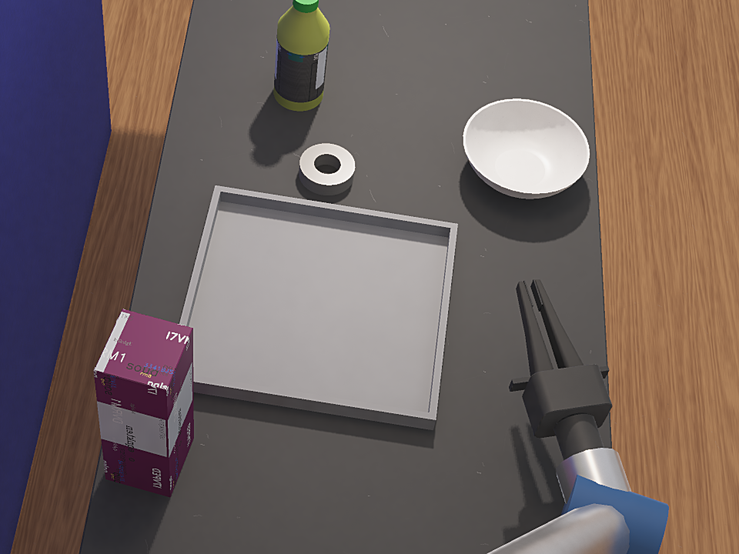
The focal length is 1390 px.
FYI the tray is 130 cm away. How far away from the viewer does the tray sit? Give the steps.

Depth = 130.0 cm (from the question)
Answer: 130.0 cm
